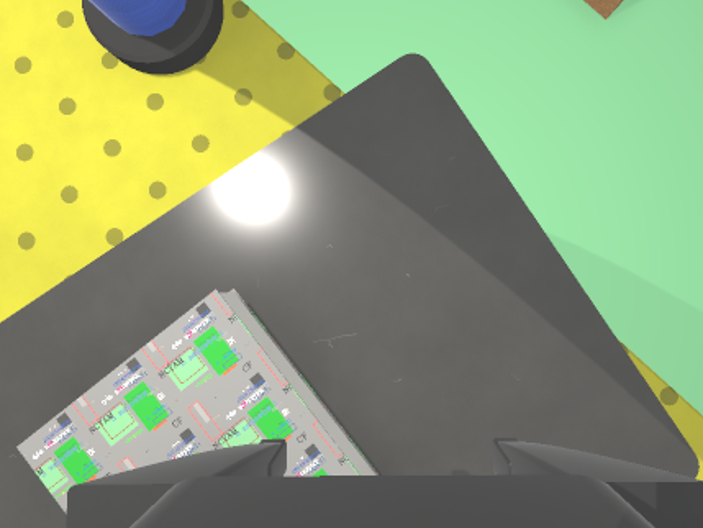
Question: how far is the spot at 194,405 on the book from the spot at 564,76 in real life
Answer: 128.9 cm

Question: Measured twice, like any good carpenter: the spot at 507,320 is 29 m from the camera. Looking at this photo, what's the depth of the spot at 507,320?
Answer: That 29 m doesn't fit this picture. I'd estimate 29.2 cm.

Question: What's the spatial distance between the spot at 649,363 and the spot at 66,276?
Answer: 131.8 cm

